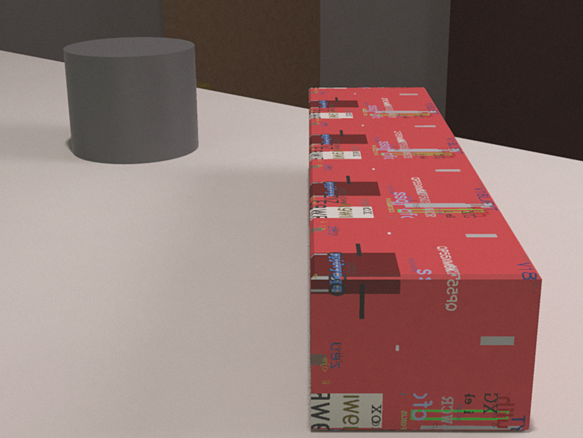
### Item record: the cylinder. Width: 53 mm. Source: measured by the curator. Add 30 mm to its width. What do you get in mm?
That would be 83 mm.

